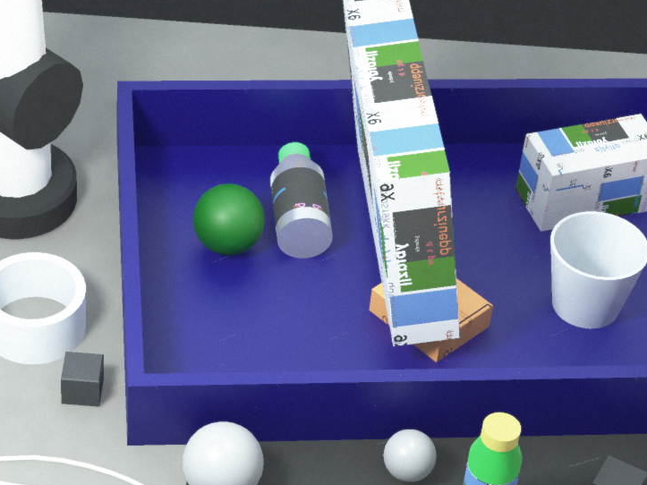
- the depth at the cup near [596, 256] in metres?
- around 1.83 m
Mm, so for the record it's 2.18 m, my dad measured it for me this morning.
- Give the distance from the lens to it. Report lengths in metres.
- 2.18 m
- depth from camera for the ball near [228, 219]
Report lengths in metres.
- around 2.13 m
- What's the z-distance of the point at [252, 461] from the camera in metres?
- around 1.9 m
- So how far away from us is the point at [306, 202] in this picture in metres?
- around 2.17 m
